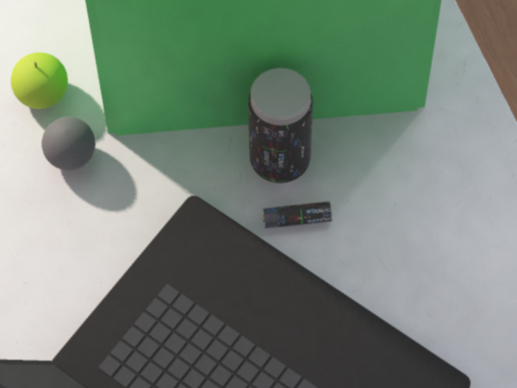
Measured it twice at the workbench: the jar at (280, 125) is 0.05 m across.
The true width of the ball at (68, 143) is 0.04 m.
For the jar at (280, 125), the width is 0.05 m.
